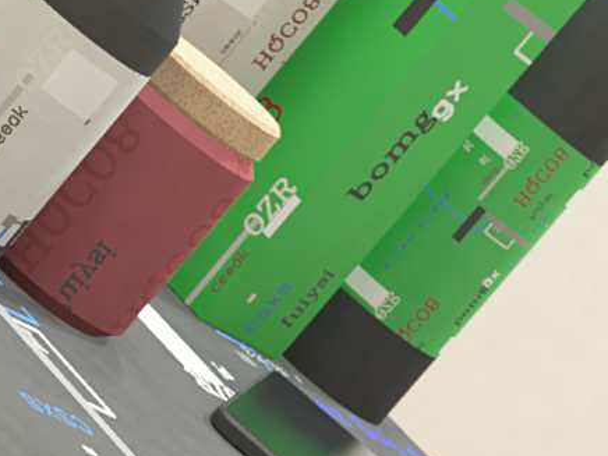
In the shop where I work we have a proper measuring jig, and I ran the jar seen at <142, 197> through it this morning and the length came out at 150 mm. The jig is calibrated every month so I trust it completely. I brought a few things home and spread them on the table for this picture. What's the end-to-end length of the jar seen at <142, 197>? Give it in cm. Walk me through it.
Physical span = 15.0 cm, as given
No estimate is needed, so the answer is 15.0 cm.
